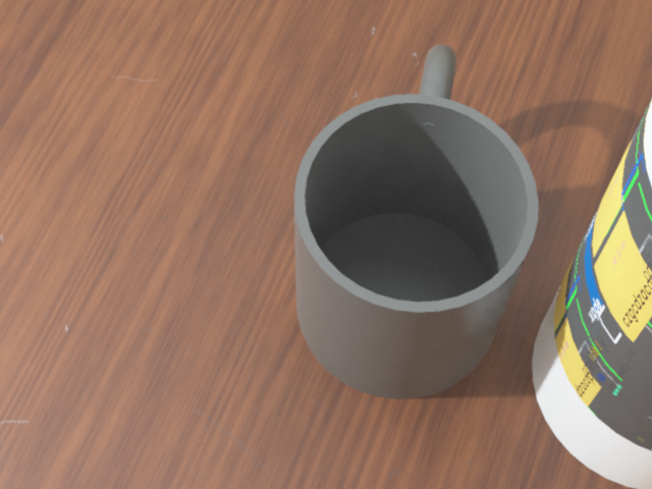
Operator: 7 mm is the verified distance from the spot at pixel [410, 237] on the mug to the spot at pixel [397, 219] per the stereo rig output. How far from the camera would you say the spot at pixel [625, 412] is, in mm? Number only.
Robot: 295
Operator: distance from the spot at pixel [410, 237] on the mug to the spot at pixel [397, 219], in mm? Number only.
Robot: 7
